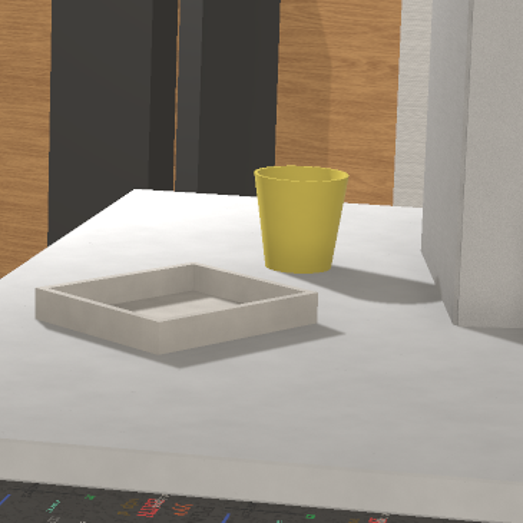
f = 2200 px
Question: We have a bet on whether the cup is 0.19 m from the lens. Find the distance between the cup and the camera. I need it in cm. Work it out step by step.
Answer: Actual size ≈ 7.7 cm
Opposite edges: (260, 219), (340, 219)
Size in pixels = 340 - 260 = 80 px
Distance from the camera = focal length · actual size / size in pixels = 2200 · 7.7 / 80 = 211.8 cm
